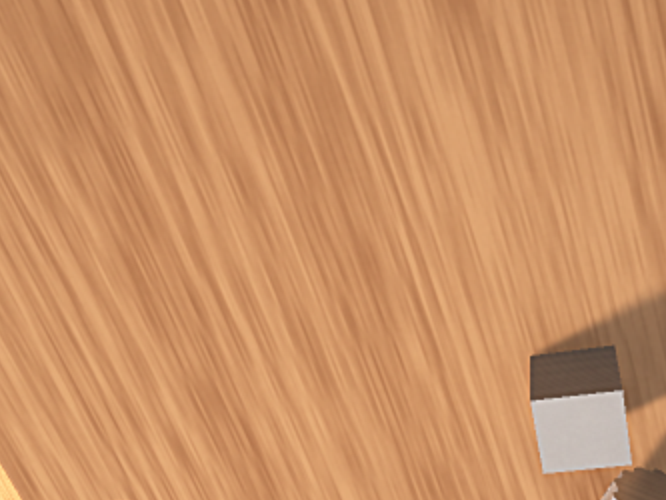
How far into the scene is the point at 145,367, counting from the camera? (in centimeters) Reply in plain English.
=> Estimated at 34 centimeters.
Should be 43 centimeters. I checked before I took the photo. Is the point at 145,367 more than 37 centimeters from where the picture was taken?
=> yes
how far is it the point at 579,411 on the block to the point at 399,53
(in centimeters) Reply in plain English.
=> Straight line: 15 centimeters.
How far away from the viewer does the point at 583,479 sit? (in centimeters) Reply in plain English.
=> The camera is 42 centimeters from the point at 583,479.
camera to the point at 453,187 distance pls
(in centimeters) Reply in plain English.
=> The camera is 37 centimeters from the point at 453,187.
